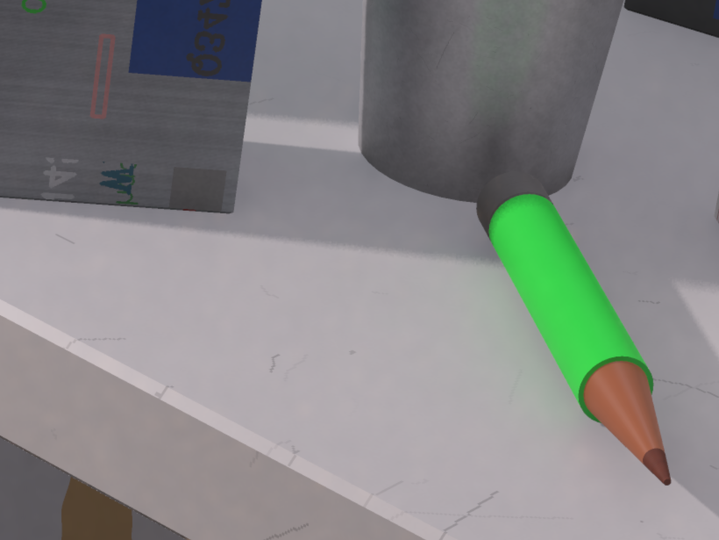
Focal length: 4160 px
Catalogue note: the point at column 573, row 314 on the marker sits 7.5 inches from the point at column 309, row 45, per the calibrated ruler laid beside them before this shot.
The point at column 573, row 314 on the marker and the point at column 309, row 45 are 7.5 inches apart.
